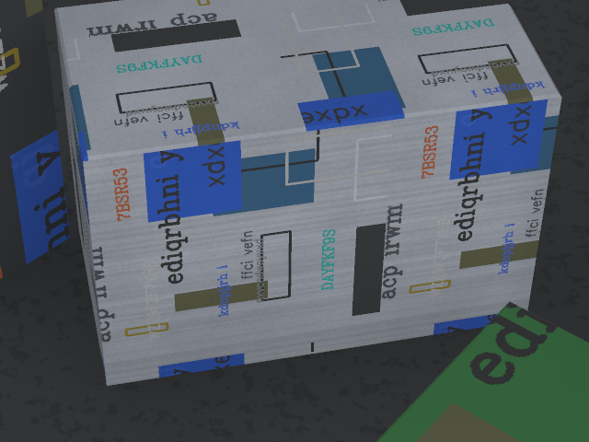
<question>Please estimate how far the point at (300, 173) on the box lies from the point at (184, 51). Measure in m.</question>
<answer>0.045</answer>
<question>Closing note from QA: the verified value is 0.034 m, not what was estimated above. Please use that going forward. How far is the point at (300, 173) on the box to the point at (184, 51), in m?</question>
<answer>0.034</answer>
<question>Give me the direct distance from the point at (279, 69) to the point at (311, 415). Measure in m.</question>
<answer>0.07</answer>
